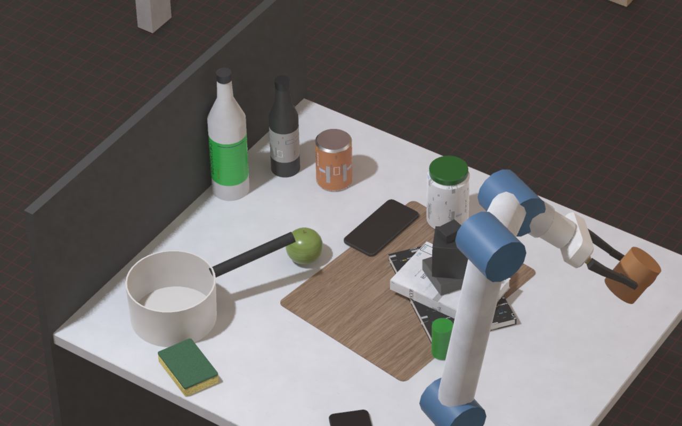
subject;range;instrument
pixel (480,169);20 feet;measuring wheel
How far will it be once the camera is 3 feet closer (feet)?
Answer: 17 feet.
